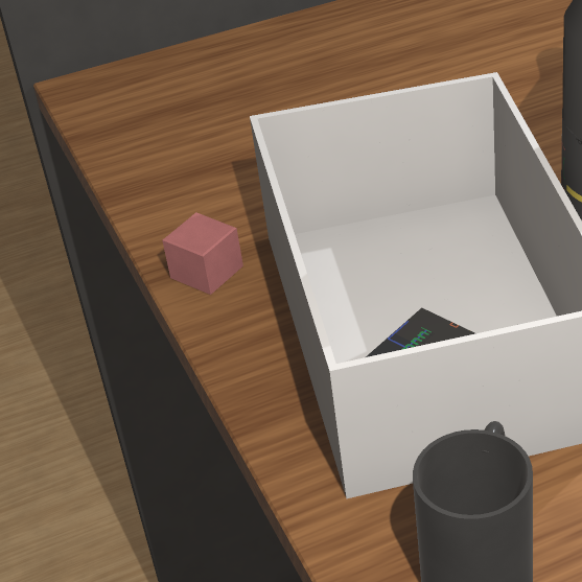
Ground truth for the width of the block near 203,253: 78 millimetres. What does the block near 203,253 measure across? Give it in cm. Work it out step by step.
Actual size = 7.8 cm (your figure)
There's nothing to calculate: the width is 7.8 cm.
